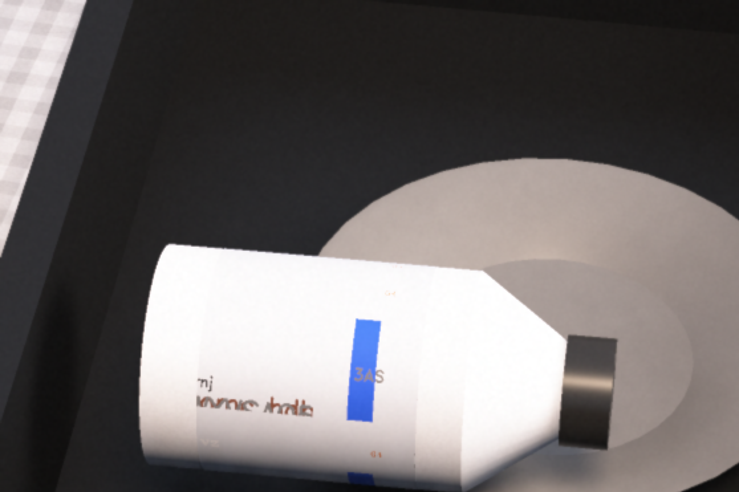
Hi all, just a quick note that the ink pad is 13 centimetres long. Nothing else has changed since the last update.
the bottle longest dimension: 12 centimetres
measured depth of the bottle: 77 centimetres
